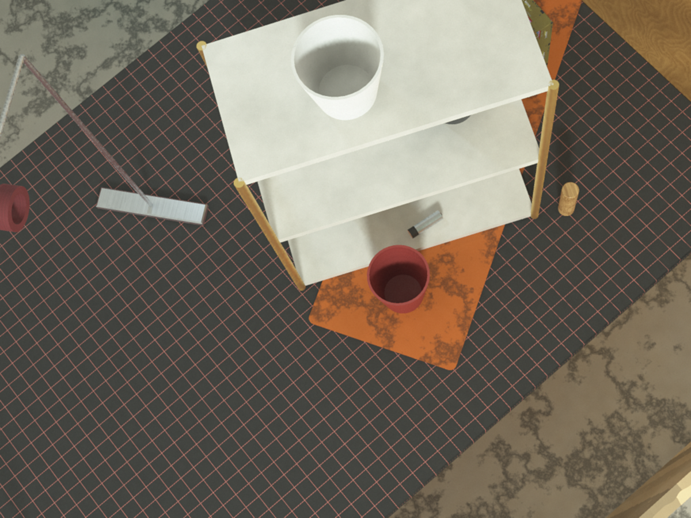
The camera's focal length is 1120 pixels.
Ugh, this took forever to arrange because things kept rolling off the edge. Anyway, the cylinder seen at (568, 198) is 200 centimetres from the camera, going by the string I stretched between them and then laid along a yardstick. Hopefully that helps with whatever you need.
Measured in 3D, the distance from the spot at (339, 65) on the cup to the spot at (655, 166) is 79 centimetres.
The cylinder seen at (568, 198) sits 200 centimetres from the camera.
